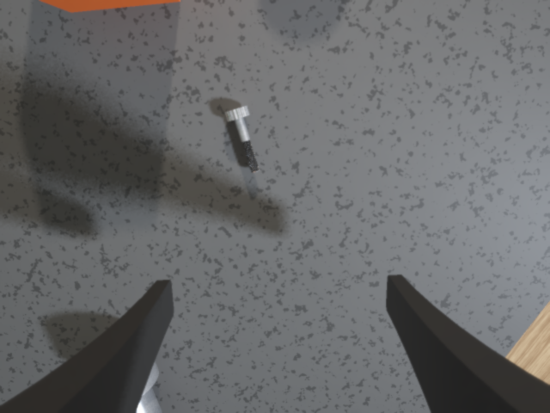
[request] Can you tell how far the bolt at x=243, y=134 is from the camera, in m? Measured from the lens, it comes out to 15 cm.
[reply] 0.15 meters
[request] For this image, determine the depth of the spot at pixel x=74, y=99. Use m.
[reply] roughly 0.153 meters
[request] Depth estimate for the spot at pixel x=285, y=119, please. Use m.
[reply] roughly 0.154 meters
